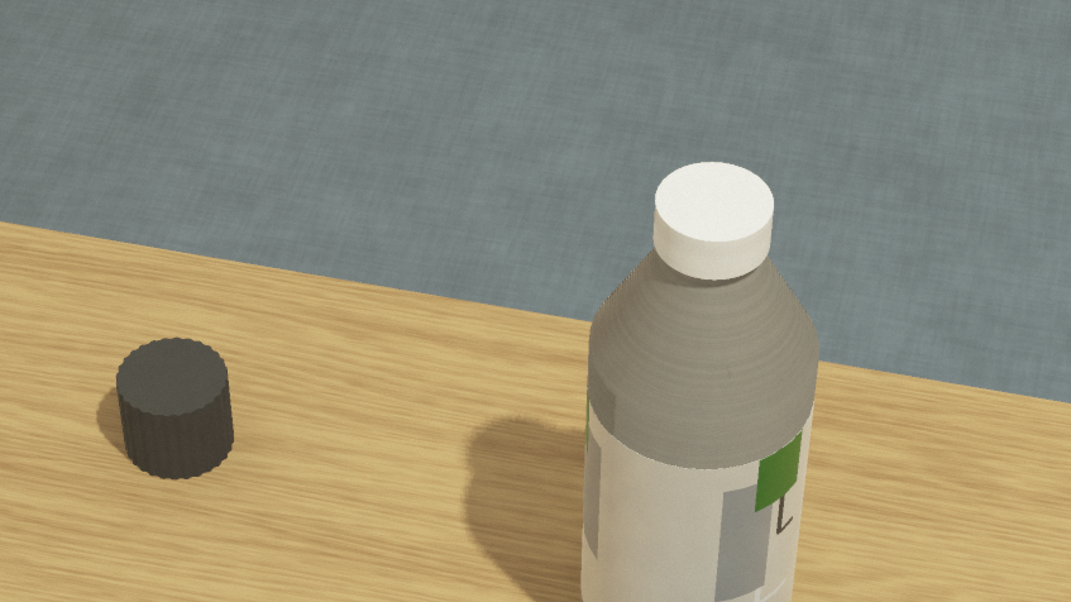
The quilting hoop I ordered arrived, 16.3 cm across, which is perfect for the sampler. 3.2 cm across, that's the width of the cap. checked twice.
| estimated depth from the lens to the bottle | 71.4 cm |
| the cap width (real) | 3.2 cm |
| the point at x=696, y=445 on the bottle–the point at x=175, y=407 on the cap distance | 18.4 cm |
